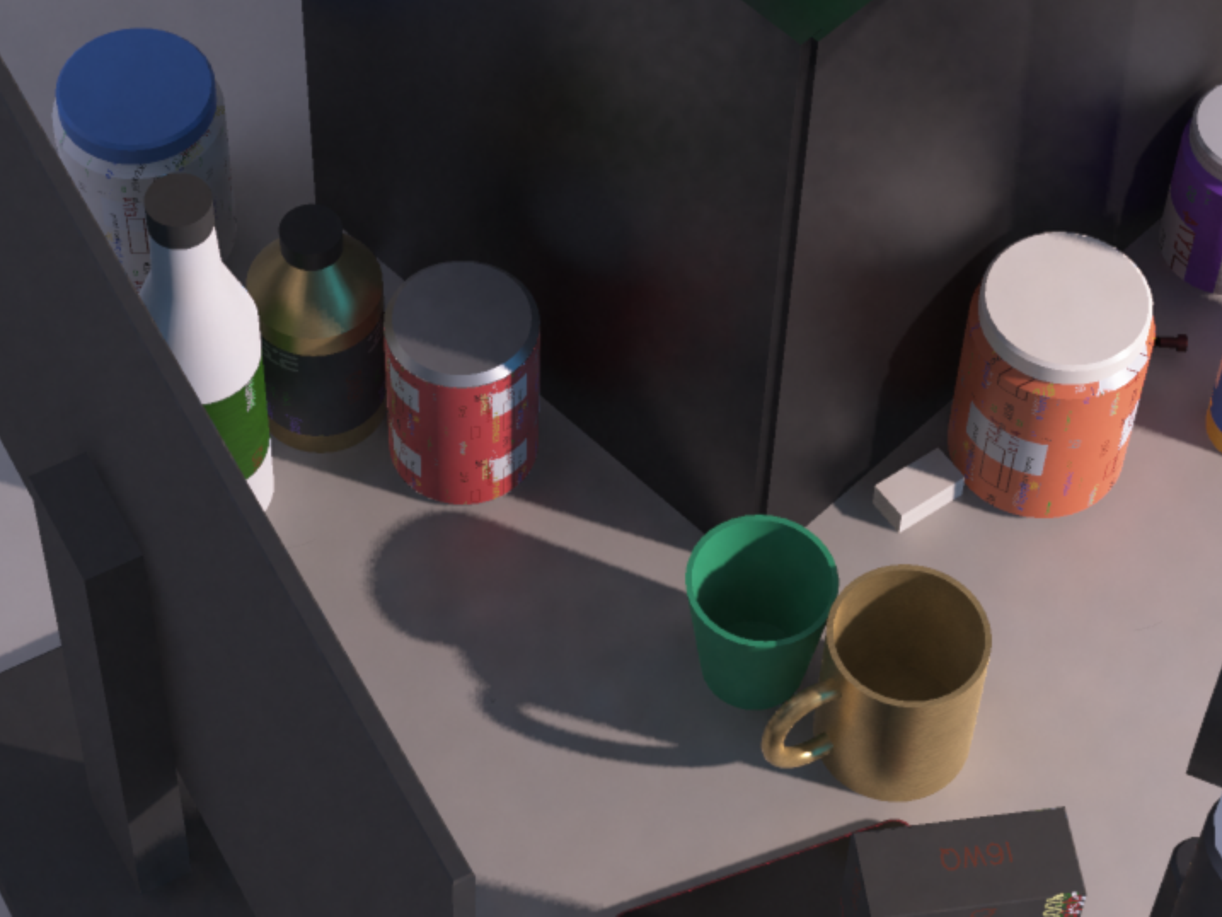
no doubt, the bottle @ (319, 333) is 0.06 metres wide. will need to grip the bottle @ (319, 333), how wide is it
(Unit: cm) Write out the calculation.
Actual span ≈ 6.0 cm (from the question)
There's nothing to calculate: the width is 6.0 cm.
